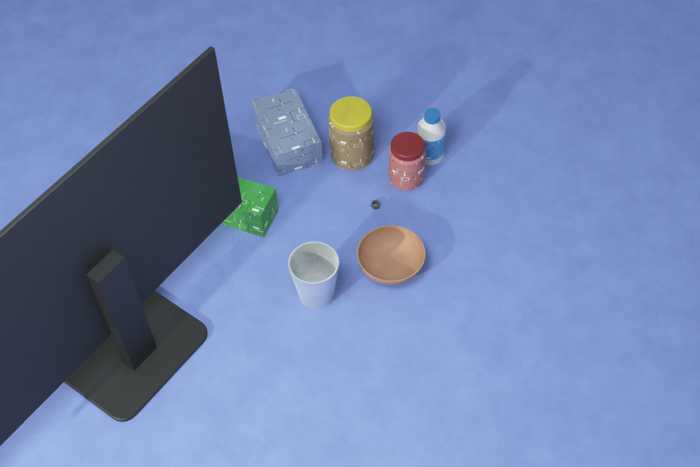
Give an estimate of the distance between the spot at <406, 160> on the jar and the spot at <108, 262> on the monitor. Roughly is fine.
2 ft
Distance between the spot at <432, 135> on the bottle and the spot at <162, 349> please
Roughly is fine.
2 ft
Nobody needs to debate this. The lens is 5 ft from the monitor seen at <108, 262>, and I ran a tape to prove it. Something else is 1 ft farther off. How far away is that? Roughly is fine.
6 ft
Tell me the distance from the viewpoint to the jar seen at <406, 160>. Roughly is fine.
6 ft
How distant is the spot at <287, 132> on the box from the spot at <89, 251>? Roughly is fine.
2 ft
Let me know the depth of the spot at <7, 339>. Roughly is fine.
5 ft
